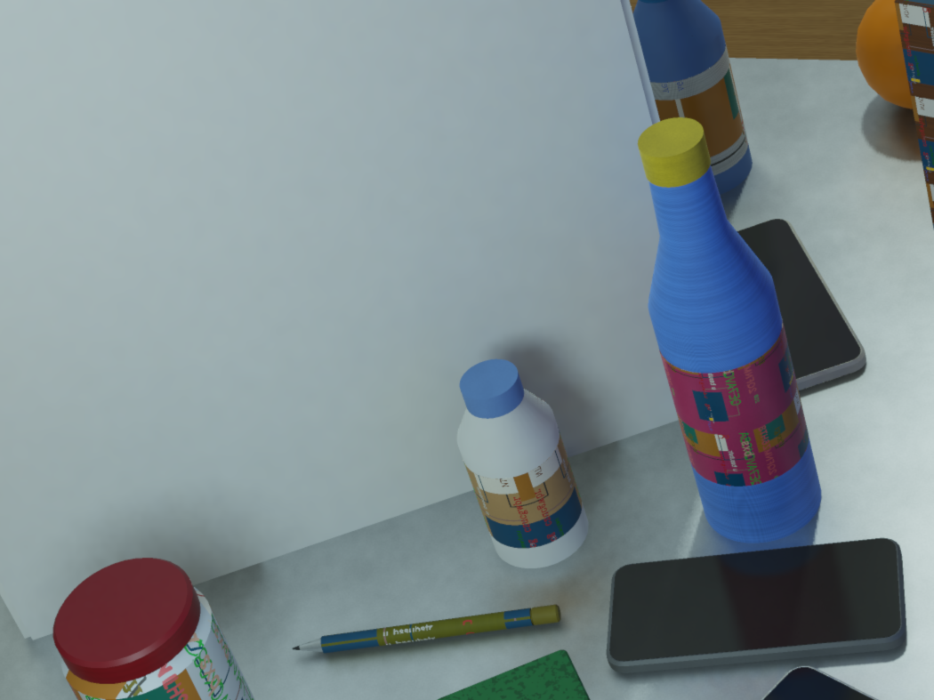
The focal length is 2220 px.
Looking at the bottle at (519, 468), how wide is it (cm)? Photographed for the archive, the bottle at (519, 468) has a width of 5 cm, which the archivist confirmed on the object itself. 5 centimeters
